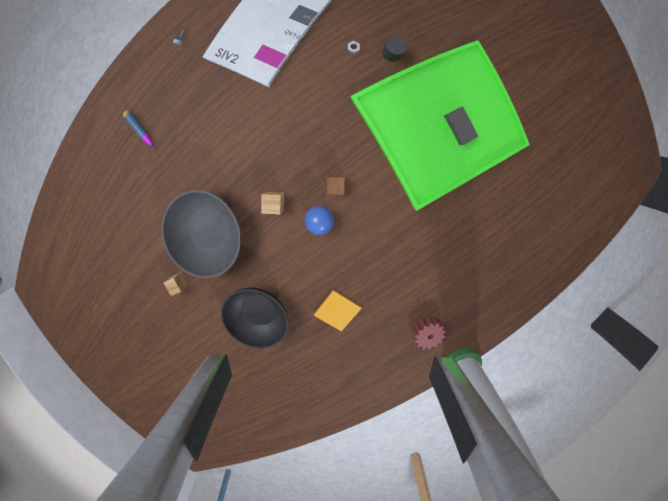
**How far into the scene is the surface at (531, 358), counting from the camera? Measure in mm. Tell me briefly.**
The surface at (531, 358) is at a depth of 1440 mm.

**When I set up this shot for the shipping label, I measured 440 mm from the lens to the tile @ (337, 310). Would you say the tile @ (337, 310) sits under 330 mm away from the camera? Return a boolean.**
false

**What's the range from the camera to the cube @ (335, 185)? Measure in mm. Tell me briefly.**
Relative to the camera, the cube @ (335, 185) sits at a depth of 359 mm.

